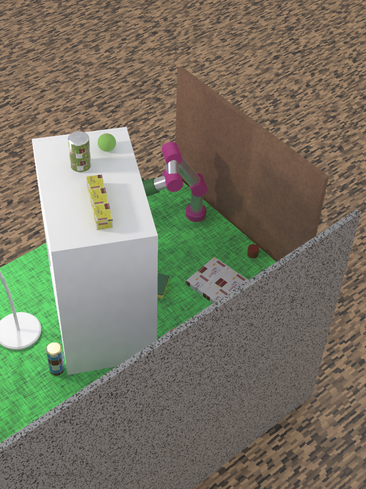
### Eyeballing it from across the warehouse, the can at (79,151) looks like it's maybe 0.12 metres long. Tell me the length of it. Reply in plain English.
It's 0.13 metres long.

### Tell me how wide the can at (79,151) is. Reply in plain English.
About 0.06 metres across.

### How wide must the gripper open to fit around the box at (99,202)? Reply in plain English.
0.05 metres

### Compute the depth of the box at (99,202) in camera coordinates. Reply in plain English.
Somewhere near 2.52 metres.

